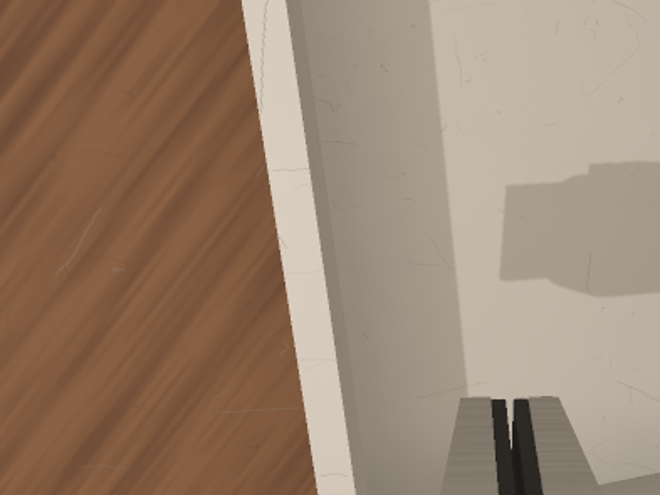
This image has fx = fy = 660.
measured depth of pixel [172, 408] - 22.5 cm
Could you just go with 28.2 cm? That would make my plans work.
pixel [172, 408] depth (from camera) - 22.5 cm
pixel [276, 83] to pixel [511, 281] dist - 11.9 cm
